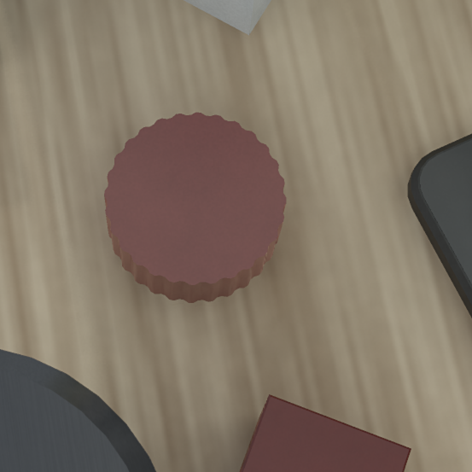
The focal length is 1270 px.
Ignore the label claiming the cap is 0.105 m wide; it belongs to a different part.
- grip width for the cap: 0.044 m
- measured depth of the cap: 0.312 m
